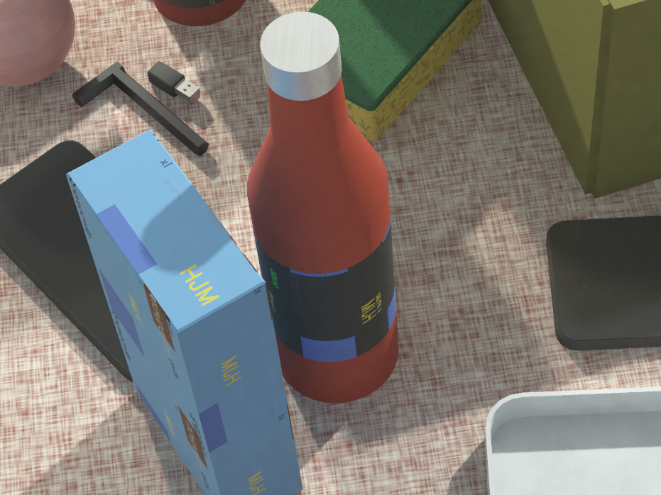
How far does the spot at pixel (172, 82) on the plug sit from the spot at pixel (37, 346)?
16.9 cm.
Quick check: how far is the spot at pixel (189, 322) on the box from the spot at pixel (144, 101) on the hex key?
30.6 cm.
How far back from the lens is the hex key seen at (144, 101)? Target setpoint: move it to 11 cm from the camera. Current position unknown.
93.9 cm.
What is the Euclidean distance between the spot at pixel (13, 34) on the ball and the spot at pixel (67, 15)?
3.5 cm.
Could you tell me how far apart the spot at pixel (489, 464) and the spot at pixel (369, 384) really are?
7.5 cm.
